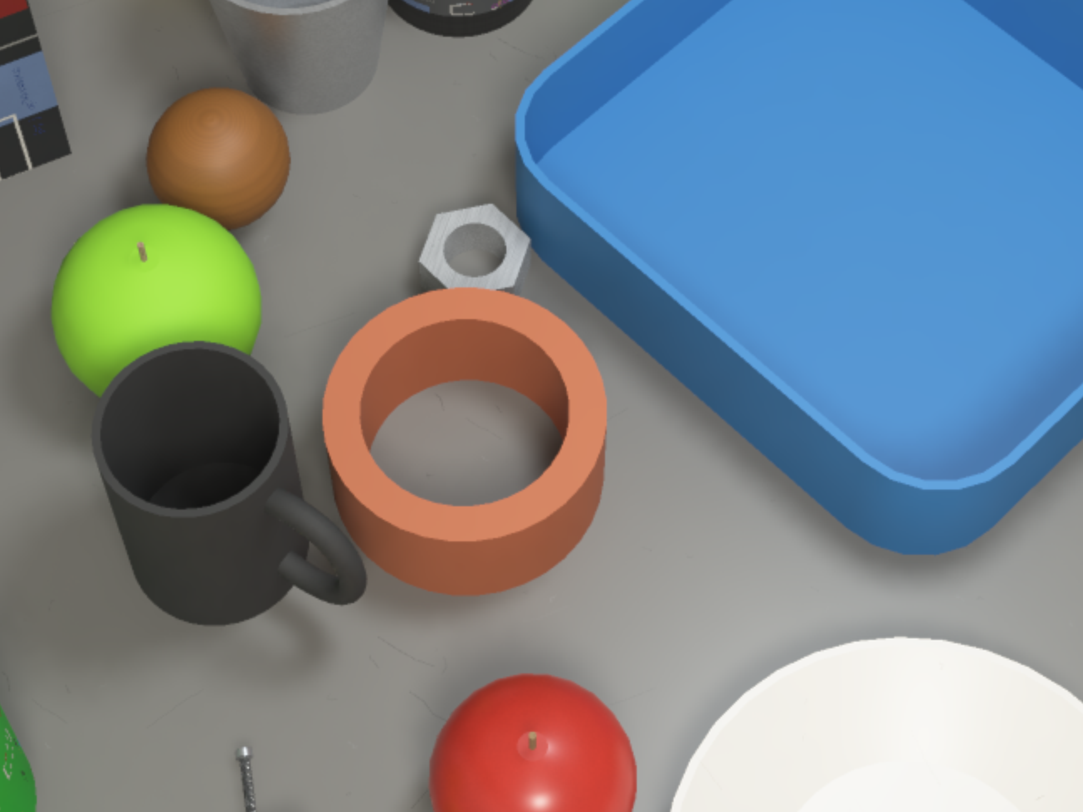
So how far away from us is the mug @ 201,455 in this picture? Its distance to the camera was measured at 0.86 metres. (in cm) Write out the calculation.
Distance ≈ 86.0 cm (from the question)
So the depth is 86.0 cm.
